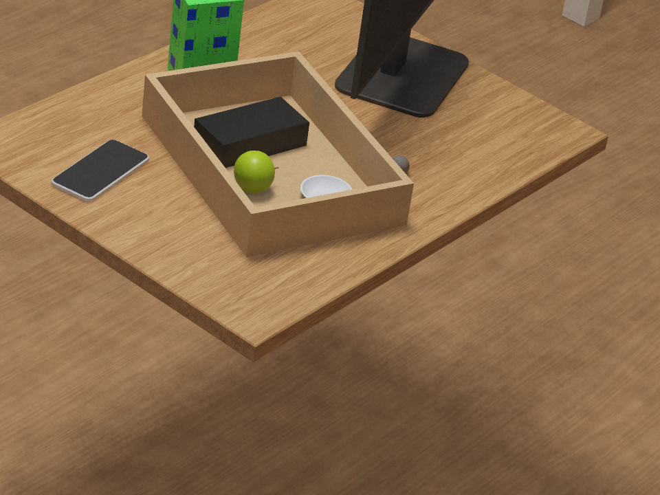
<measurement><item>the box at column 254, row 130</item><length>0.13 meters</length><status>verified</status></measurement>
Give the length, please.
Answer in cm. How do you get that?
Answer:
True size ~ 13.0 cm (from the question)
Answer: 13.0 cm
